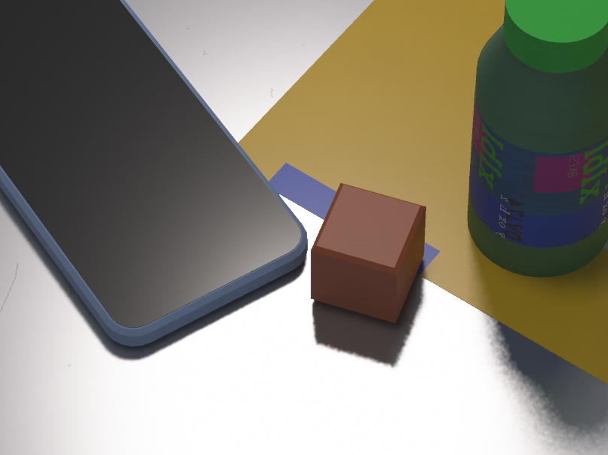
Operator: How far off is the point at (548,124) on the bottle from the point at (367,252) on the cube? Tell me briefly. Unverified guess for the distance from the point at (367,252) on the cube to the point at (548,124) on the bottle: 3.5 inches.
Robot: About 2.7 inches apart.
